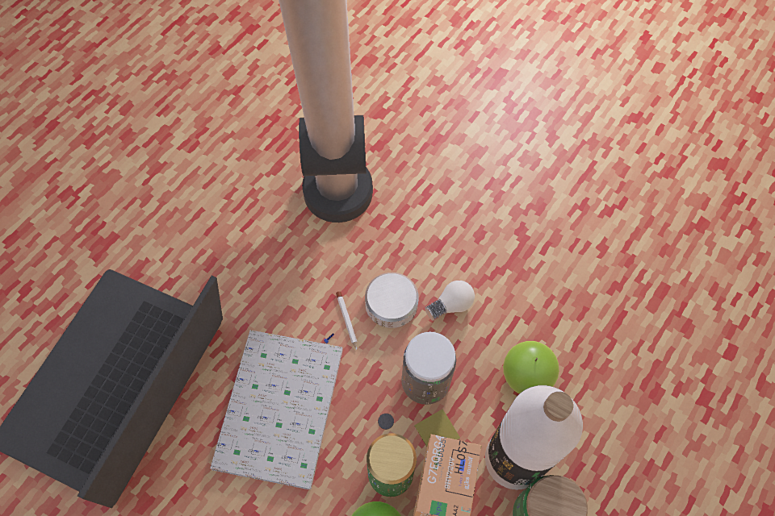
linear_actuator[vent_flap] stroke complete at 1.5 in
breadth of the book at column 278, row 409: 6 in
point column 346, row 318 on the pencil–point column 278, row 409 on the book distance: 7 in
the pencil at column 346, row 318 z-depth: 47 in
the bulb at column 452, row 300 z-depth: 46 in
